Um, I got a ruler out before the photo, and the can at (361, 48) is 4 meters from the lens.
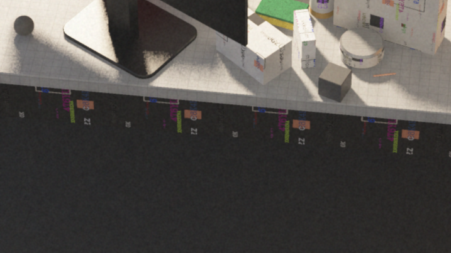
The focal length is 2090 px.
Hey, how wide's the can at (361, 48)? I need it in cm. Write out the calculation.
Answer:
Distance from the camera = 400.0 cm, as given
Endpoints: (339, 48), (384, 48)
Size in the image = 384 − 339 = 45 px
True size = distance from the camera × size in the image ÷ focal length = 400.0 × 45 ÷ 2090 = 8.6 cm
